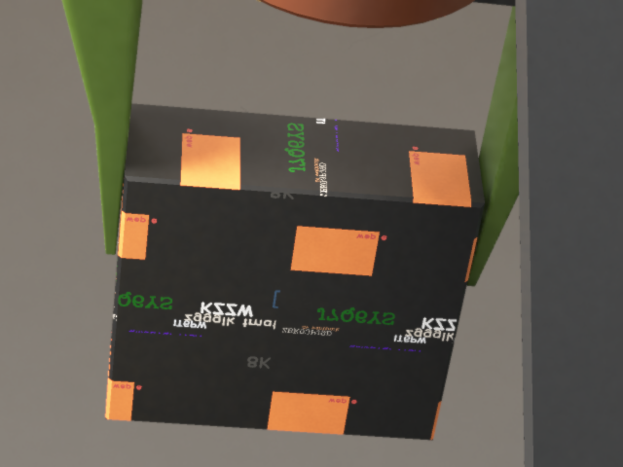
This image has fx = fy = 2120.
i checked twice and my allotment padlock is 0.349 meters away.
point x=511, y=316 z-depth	0.801 meters.
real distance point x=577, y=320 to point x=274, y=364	0.168 meters.
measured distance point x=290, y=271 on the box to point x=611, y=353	0.145 meters.
